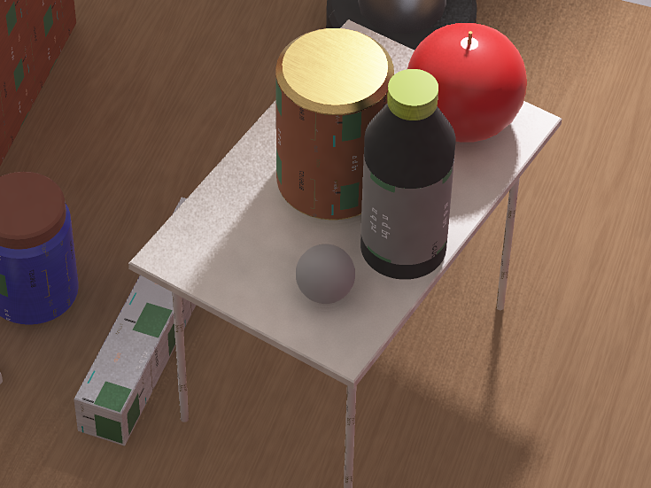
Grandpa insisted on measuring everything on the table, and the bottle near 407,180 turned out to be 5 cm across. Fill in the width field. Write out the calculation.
Actual size ≈ 5.0 cm, as given
So the width is 5.0 cm.
